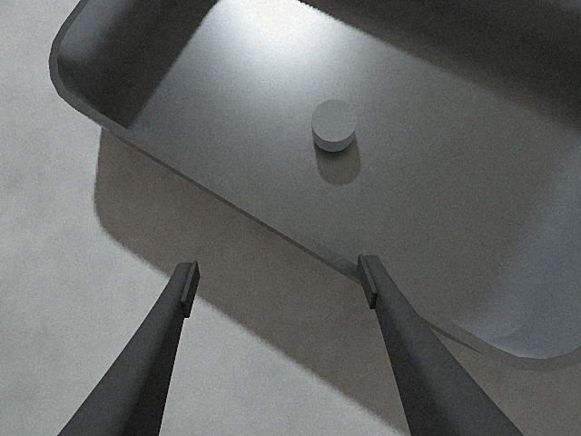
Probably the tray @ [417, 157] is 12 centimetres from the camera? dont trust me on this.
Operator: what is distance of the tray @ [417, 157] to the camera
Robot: It's about 20.4 centimetres away.
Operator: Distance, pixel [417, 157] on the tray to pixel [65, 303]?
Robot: It comes to 23.4 centimetres.
